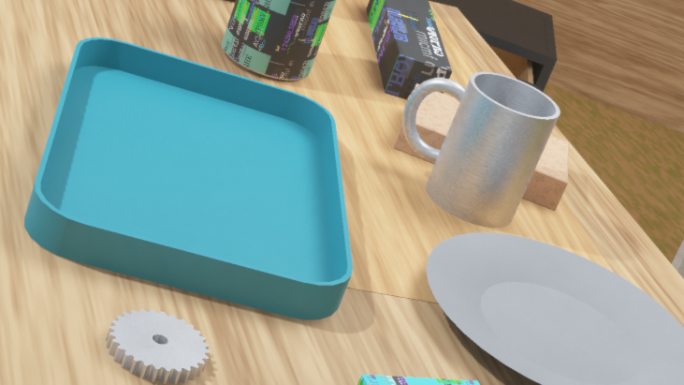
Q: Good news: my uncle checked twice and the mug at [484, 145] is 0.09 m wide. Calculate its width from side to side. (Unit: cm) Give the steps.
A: Real span = 9.0 cm (your figure)
Answer: 9.0 cm
